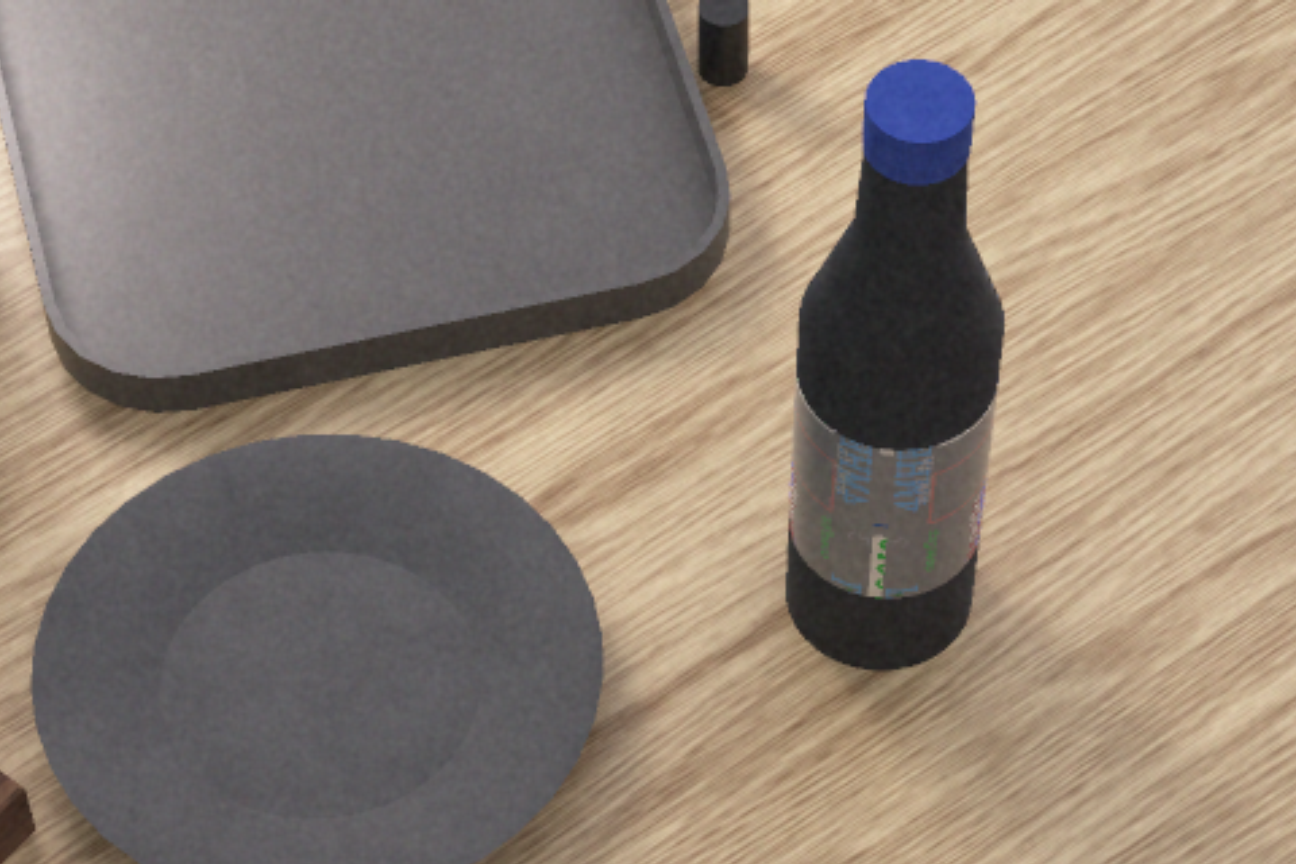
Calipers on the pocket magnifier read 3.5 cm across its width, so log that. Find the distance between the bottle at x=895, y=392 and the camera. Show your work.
Physical size ≈ 5.8 cm
Edge pixels: (798, 355), (997, 373)
Size in the image = √((997 - 798)² + (373 - 355)²) = 200 px
Focal length ≈ 3920 px
Distance from the camera = focal length · physical size / size in the image = 3920 · 5.8 / 200 = 113.7 cm
